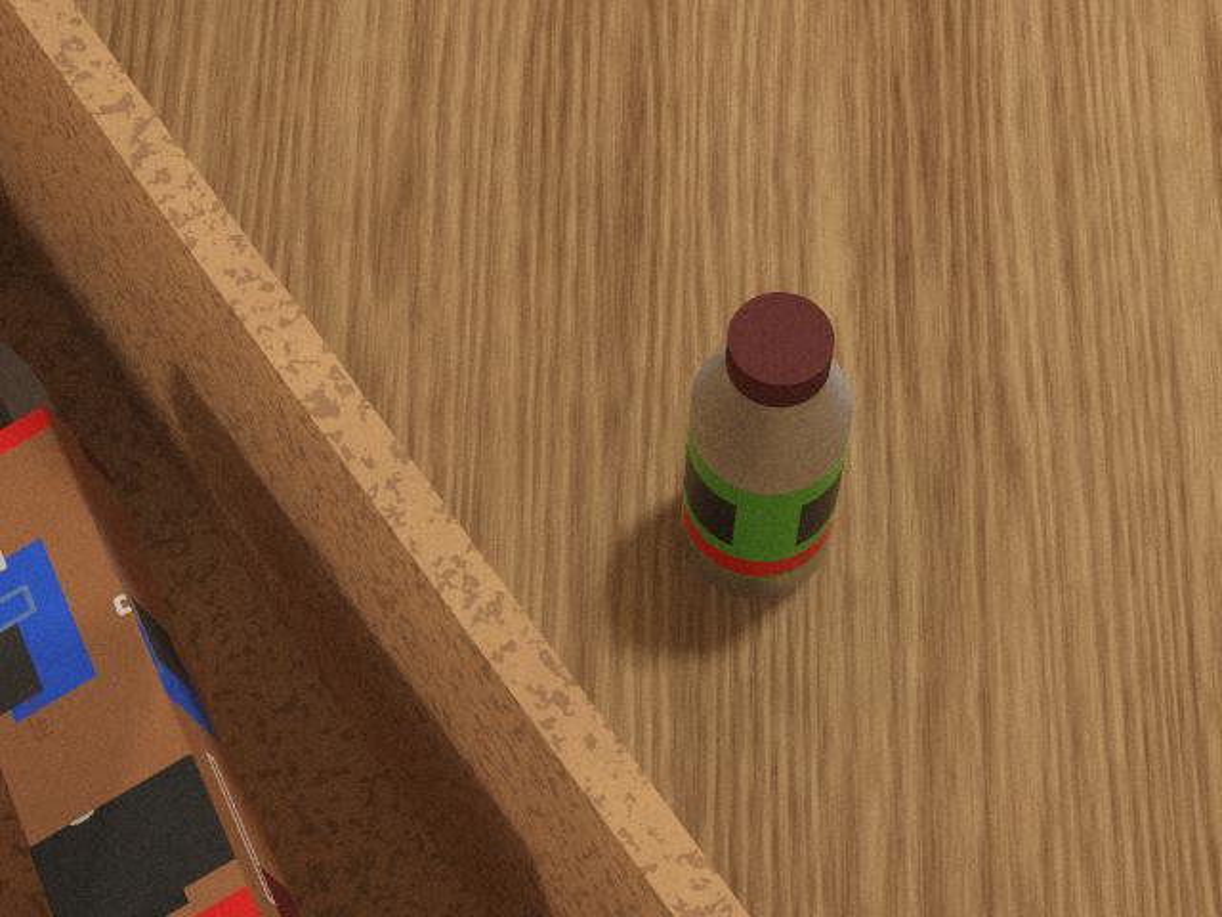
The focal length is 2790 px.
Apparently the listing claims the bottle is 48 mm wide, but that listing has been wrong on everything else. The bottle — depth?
It's about 795 mm away.
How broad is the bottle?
Close to 46 mm.
